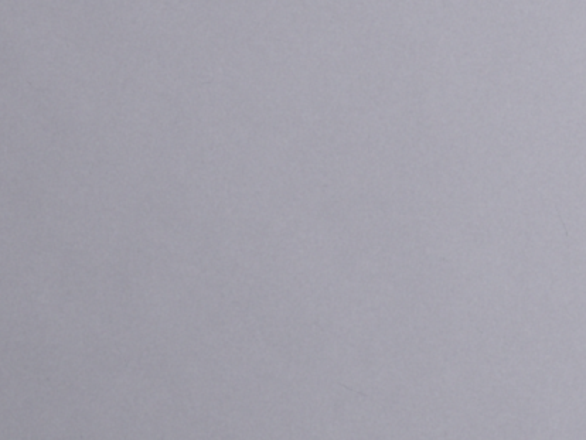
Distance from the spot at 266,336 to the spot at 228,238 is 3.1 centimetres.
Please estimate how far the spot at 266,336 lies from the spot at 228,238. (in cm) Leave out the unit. 3.1
